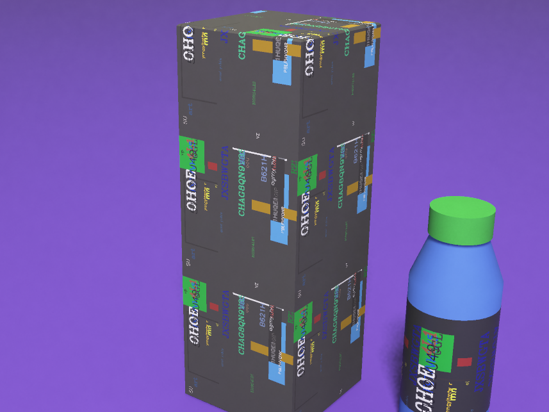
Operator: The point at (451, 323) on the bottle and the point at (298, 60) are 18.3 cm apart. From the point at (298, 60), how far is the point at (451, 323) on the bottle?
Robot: 18.3 cm
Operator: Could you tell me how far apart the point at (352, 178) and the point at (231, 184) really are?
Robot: 7.9 cm
